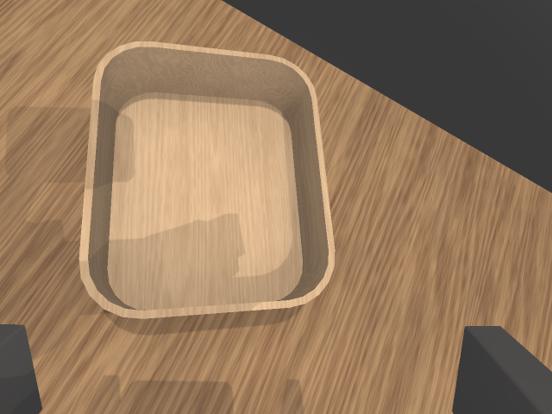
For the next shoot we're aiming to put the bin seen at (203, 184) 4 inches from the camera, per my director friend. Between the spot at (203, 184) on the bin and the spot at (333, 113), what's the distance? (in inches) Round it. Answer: roughly 5 inches
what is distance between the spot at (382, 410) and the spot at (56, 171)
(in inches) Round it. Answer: roughly 11 inches
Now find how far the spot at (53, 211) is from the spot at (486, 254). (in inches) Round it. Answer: roughly 13 inches
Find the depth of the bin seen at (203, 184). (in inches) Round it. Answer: roughly 10 inches
